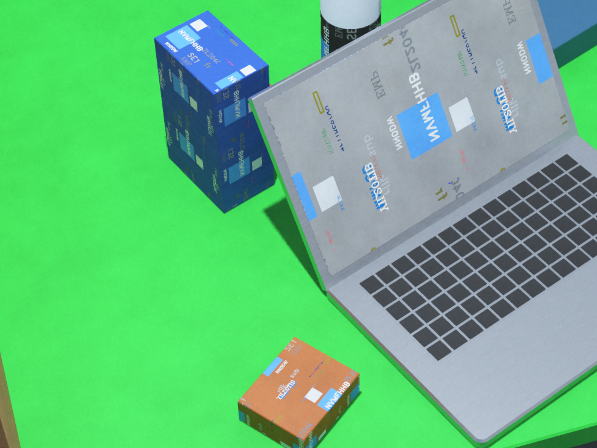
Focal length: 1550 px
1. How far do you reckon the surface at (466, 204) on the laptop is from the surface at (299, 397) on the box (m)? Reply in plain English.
Just about 0.28m.
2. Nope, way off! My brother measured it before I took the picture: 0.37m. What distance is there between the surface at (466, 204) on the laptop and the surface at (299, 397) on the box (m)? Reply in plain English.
It comes to 0.37m.
